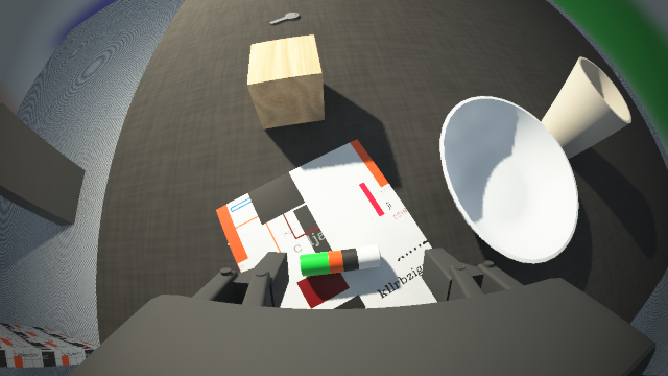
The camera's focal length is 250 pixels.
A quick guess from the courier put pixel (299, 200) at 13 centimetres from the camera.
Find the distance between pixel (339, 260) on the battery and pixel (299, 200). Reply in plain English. Around 5.5 centimetres, point to point.
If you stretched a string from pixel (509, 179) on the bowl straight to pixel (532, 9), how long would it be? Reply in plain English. About 62 centimetres, straight-line.
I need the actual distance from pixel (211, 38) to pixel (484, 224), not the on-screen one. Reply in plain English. Around 40.6 centimetres, point to point.
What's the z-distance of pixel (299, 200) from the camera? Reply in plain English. It's about 18.2 centimetres away.
